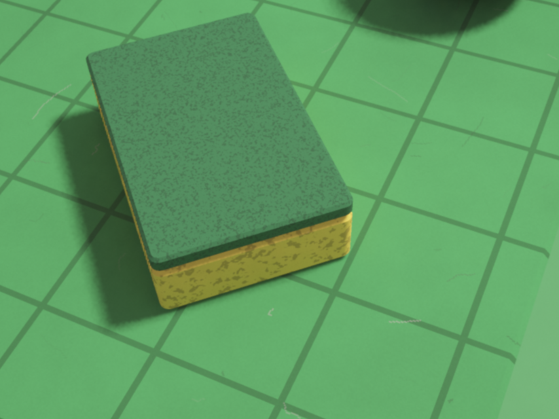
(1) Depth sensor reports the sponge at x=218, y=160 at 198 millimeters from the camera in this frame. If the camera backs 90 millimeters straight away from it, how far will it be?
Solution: 288 millimeters
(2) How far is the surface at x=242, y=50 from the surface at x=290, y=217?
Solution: 58 millimeters
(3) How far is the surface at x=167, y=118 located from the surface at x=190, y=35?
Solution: 32 millimeters
